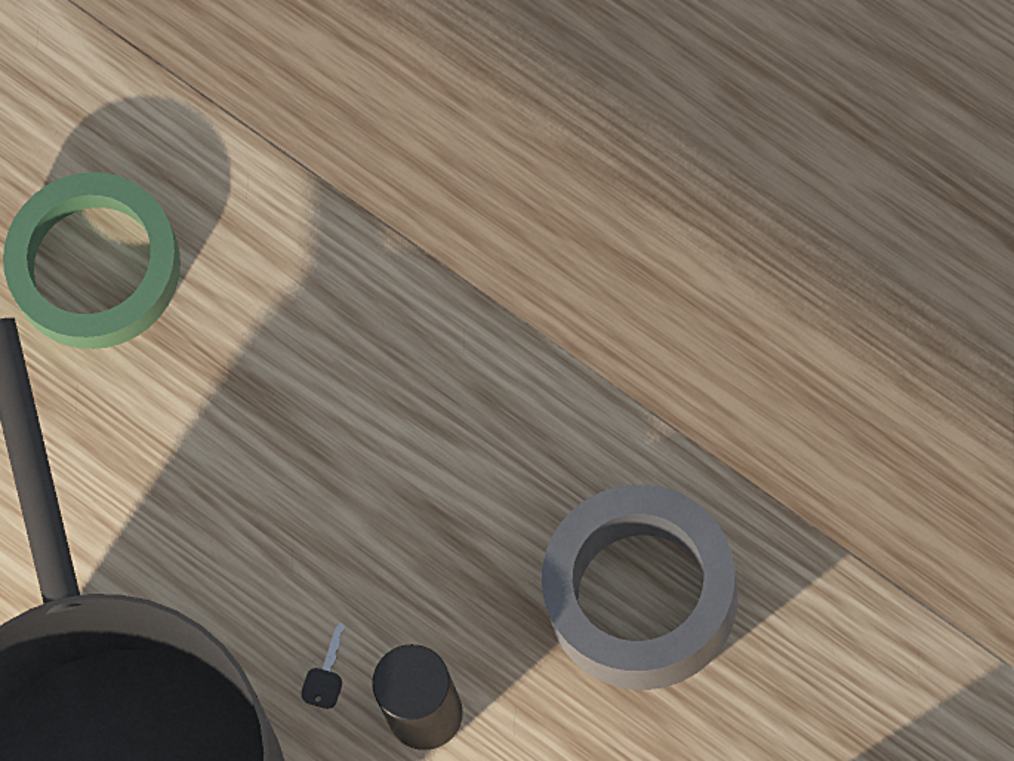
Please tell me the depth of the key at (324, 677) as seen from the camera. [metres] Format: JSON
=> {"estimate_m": 2.77}
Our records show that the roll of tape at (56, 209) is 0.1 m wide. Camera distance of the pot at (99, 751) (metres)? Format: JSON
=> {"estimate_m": 2.69}
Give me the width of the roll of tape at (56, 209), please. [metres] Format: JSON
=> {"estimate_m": 0.1}
